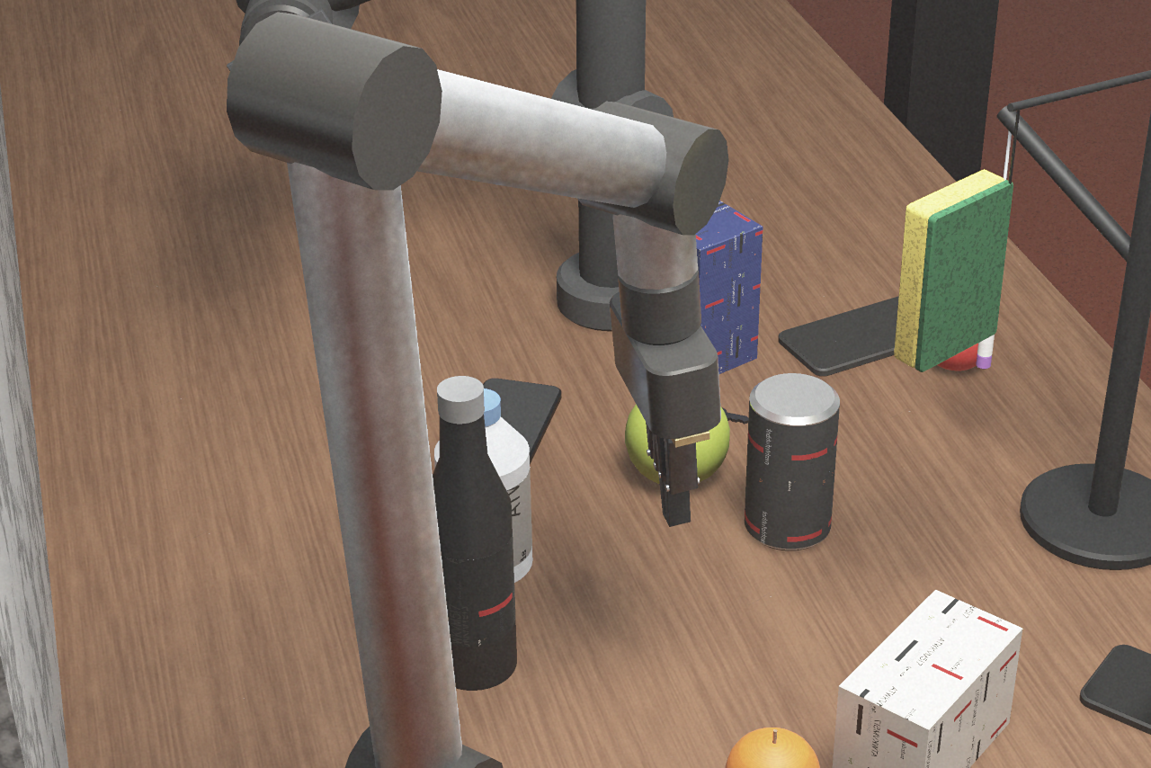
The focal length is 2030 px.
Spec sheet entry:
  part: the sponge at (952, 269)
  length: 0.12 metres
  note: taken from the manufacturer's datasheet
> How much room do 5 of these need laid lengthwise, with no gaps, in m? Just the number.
0.6
